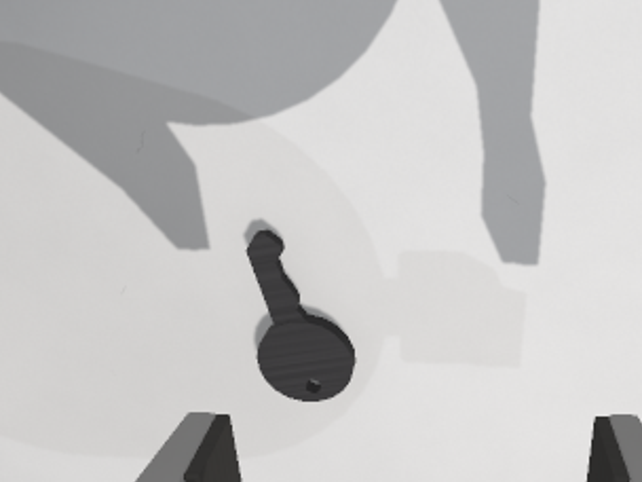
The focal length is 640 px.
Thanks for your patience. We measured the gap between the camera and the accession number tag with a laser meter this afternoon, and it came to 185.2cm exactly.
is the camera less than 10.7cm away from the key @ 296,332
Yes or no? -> No.
